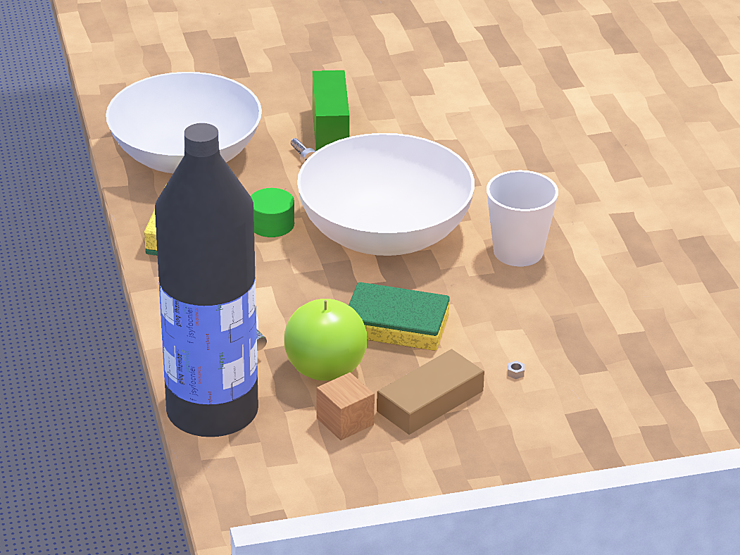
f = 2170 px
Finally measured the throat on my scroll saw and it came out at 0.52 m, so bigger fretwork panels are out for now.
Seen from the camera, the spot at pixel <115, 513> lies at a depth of 2.96 m.
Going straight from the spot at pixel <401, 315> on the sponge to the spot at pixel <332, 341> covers 0.12 m.
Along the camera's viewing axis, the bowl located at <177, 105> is 2.45 m out.
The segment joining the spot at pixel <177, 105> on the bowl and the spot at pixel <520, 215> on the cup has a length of 0.47 m.
